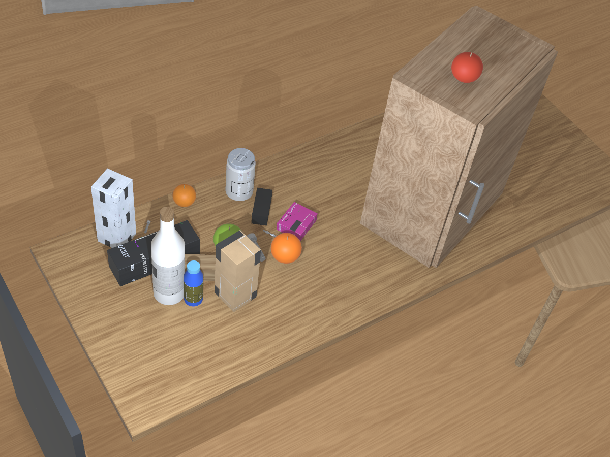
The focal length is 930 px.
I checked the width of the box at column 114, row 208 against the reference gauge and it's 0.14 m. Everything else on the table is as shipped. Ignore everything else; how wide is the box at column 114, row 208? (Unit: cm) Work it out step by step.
Physical size ≈ 14.0 cm (as stated)
There's nothing to calculate: the width is 14.0 cm.
